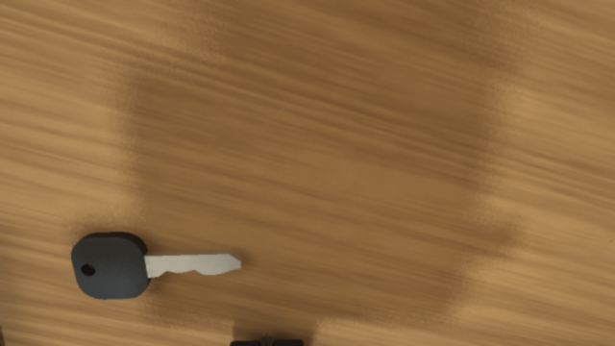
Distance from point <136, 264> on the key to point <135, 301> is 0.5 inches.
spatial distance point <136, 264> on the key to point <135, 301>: 0.5 inches
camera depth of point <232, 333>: 3.7 inches
